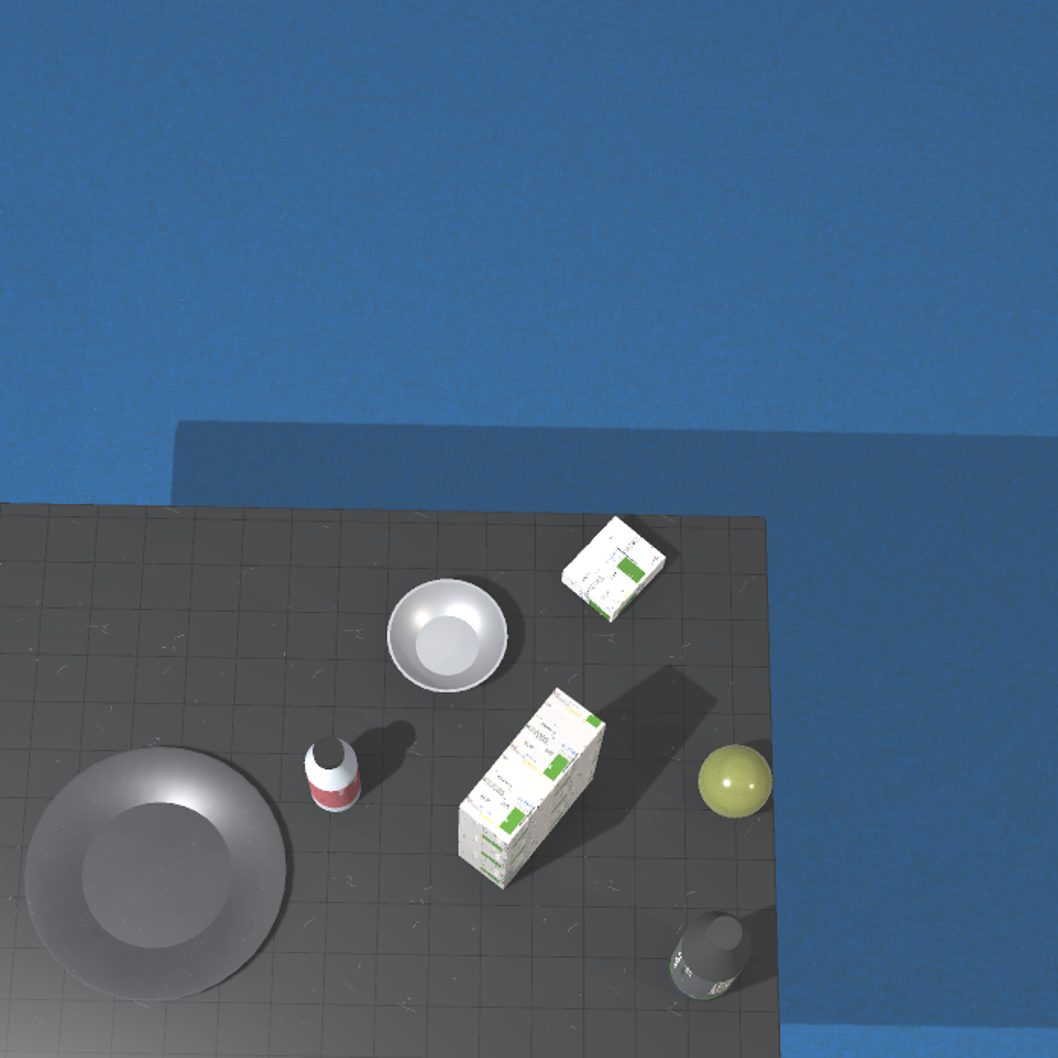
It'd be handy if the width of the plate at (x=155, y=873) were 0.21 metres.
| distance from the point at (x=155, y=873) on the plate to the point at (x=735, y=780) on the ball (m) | 0.59 |
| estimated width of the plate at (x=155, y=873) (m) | 0.26 |
